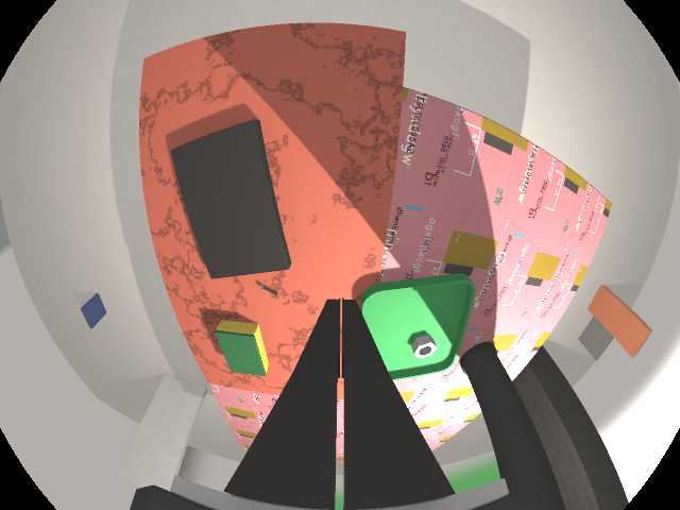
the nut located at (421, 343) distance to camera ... 37.7 cm
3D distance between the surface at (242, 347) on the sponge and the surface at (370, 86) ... 42.8 cm
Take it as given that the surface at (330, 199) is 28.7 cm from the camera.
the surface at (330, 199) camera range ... 28.7 cm
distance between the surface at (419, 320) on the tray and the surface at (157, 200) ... 46.1 cm
